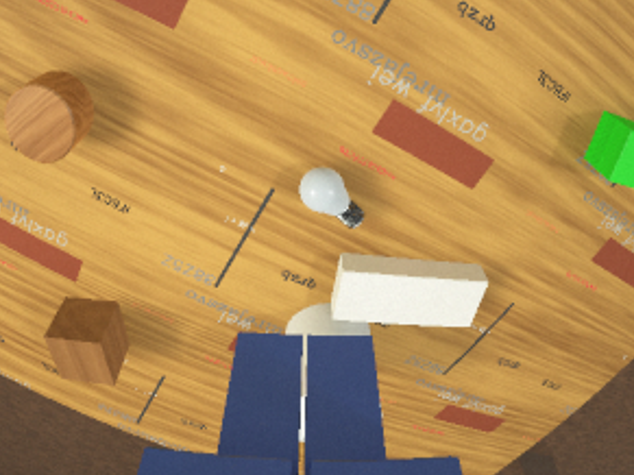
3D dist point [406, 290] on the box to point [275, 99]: 15 cm
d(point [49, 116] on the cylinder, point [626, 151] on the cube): 33 cm
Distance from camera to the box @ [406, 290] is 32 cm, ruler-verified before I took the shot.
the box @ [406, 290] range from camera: 32 cm
